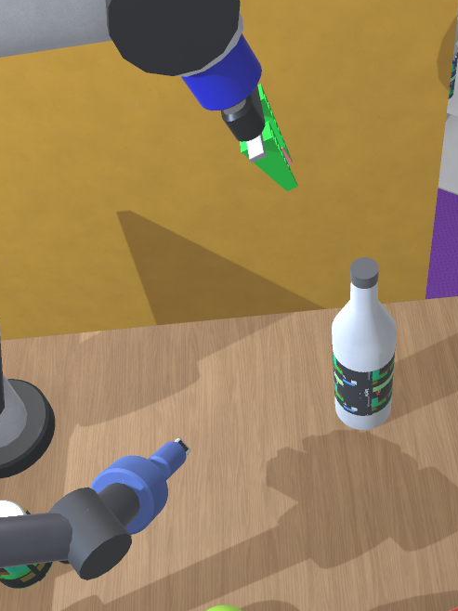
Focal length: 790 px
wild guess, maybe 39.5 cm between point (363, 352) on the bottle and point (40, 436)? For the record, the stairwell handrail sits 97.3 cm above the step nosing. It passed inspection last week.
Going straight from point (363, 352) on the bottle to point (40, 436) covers 46.4 cm.
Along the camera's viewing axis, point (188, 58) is 67.5 cm out.
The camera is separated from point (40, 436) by 108.5 cm.
